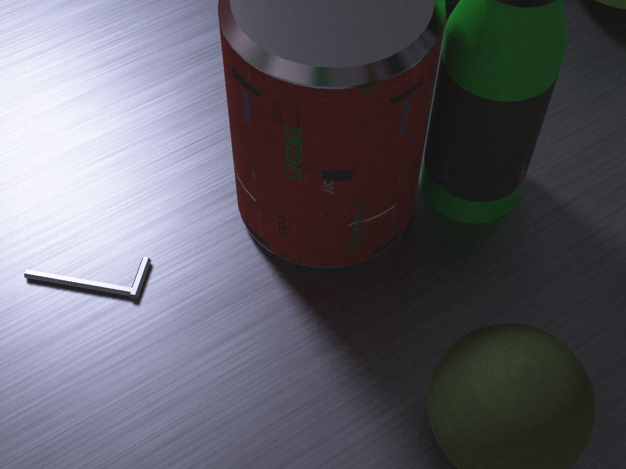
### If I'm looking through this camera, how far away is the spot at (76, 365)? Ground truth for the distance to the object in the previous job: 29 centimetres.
about 33.5 centimetres

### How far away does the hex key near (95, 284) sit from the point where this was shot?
about 35.1 centimetres

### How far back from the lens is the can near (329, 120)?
about 28.4 centimetres

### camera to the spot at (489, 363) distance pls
about 27.9 centimetres

